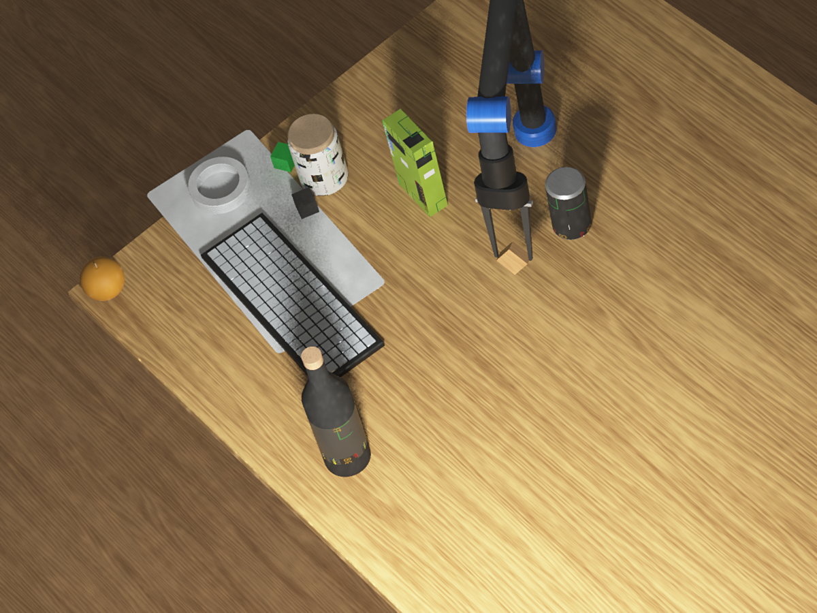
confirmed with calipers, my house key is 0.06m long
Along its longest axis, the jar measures 0.15m.
